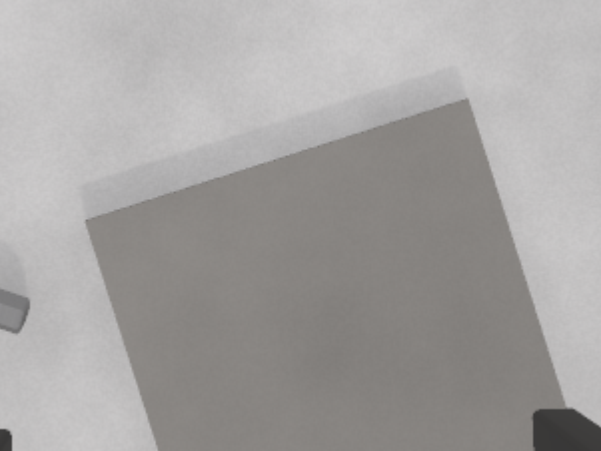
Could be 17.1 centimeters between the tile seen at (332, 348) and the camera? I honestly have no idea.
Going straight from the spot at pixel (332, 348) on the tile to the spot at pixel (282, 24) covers 7.4 centimeters.
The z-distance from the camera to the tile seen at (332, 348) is 19.7 centimeters.
